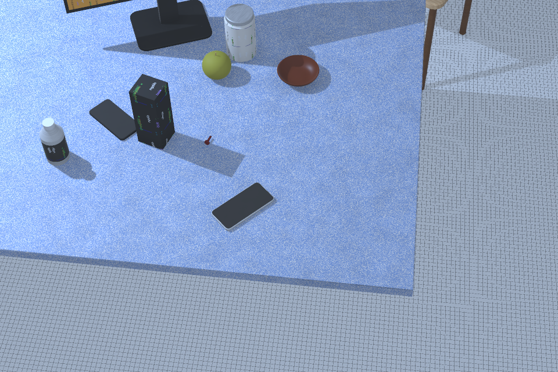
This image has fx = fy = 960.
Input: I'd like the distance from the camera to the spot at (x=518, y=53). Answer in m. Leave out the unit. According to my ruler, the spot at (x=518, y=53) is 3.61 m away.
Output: 3.61
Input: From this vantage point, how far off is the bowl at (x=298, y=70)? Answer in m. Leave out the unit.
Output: 2.45
